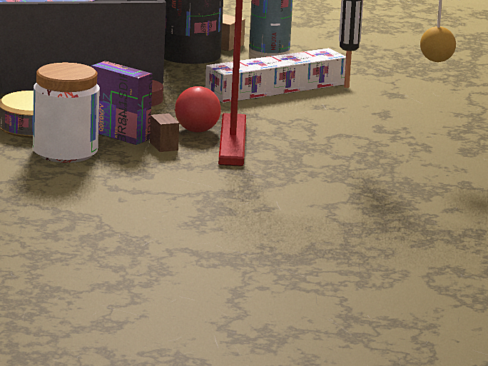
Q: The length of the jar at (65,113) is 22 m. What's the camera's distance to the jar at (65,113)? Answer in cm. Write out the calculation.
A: 22 m can't be right, so I'll go by the picture.
Physical size ~ 11.9 cm
Endpoints: (64, 162), (67, 63)
Size in the image = sqrt((67 - 64)**2 + (162 - 63)**2) = 99 px
Focal length ~ 2000 px
Depth = focal length * physical size / size in the image = 2000 * 11.9 / 99 = 240.4 cm
